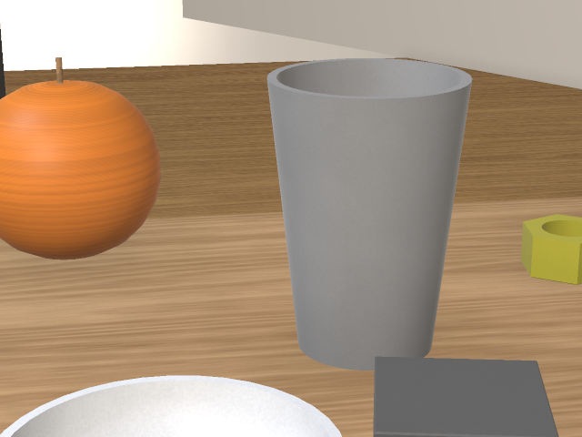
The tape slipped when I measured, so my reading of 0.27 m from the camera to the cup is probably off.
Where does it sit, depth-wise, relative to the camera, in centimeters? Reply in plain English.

Roughly 37 cm from the viewpoint.

